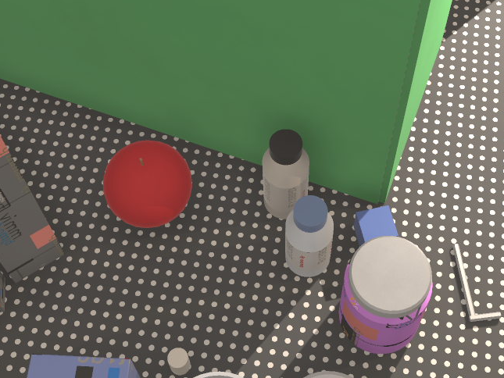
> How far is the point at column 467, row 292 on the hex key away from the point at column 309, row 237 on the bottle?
17.1 centimetres
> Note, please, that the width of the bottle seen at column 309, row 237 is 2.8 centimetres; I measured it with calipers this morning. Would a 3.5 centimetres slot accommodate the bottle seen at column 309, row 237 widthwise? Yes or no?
yes
